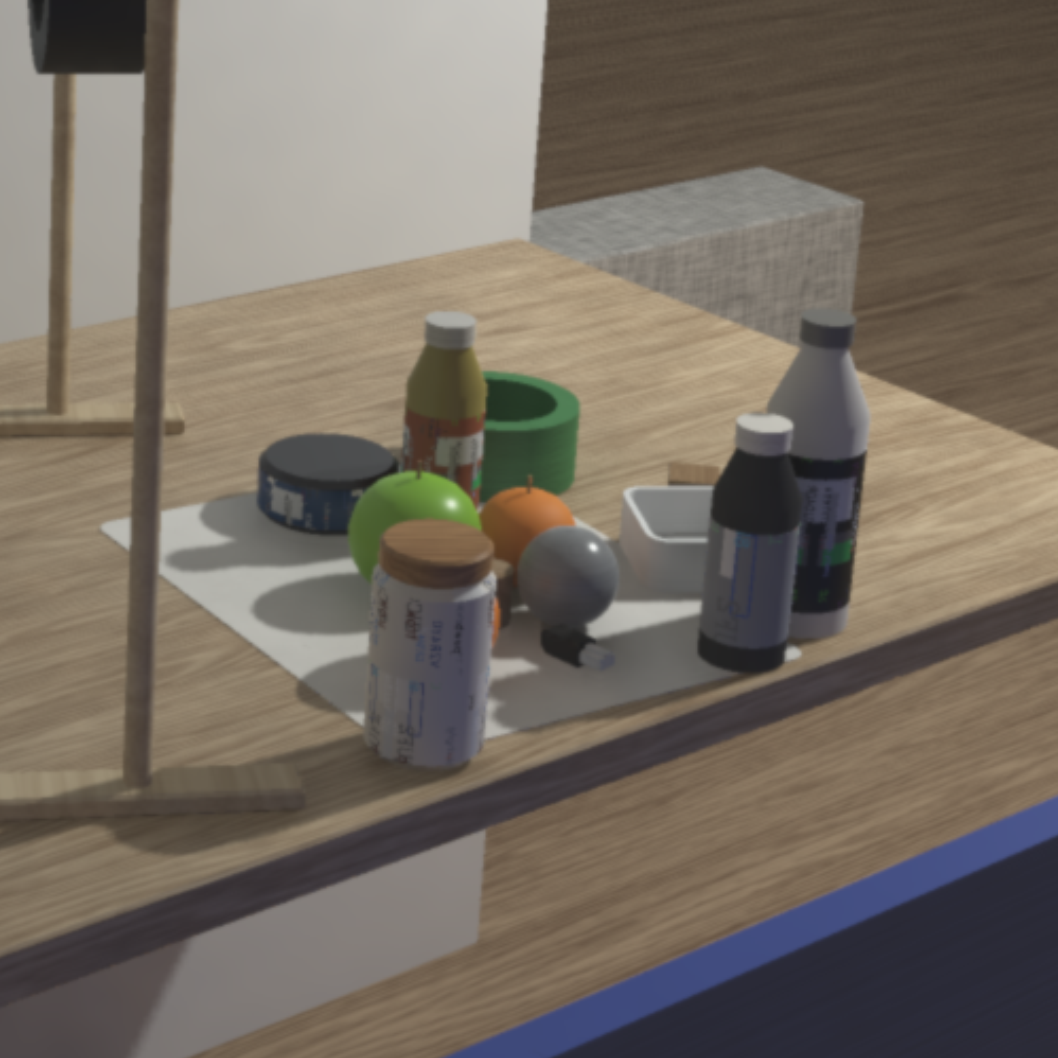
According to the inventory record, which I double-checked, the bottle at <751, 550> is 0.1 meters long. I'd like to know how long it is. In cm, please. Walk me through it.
Real span = 10.0 cm, as given
Answer: 10.0 cm
